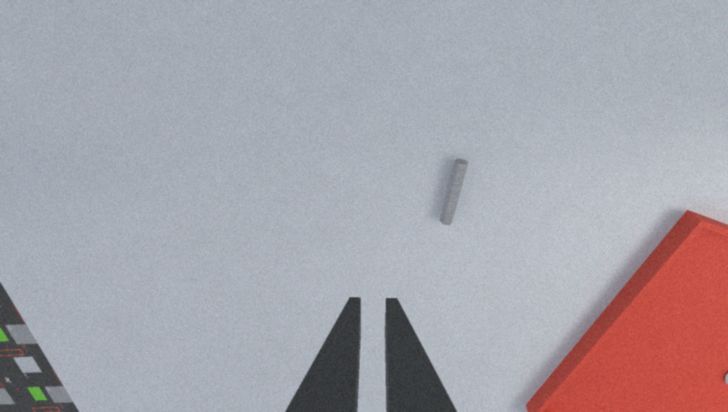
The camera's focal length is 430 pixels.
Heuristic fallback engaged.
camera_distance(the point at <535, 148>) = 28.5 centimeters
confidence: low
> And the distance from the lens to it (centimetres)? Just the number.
23.8
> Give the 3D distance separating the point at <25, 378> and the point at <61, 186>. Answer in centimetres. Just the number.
166.5
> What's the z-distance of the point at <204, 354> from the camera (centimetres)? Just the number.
32.3
